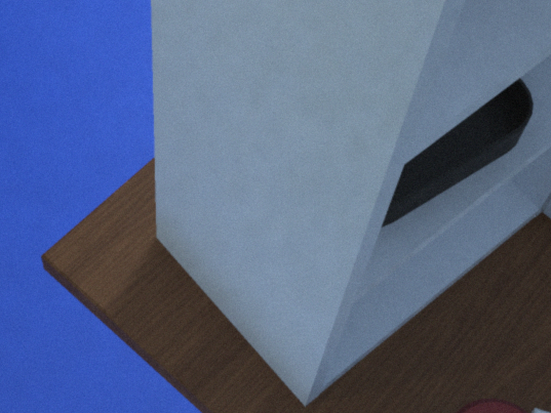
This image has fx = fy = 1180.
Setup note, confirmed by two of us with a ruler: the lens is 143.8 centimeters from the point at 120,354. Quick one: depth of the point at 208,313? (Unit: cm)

71.5 centimeters.

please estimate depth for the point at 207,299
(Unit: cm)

71.9 centimeters.

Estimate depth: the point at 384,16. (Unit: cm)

37.2 centimeters.

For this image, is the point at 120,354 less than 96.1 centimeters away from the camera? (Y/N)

N.

